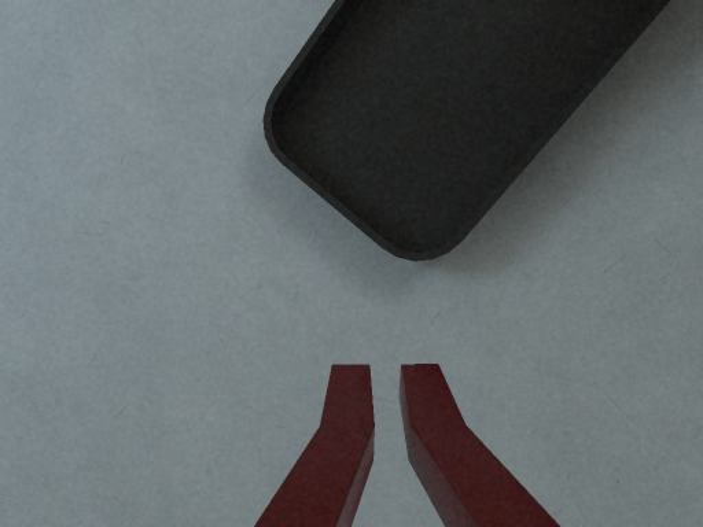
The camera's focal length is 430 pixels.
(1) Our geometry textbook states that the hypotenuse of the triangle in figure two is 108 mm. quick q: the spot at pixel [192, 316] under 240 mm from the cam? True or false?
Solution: False.
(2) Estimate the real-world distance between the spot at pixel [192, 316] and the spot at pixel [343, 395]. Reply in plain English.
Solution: 208 mm or so.
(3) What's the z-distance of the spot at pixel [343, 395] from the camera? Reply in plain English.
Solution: Roughly 101 mm from the viewpoint.
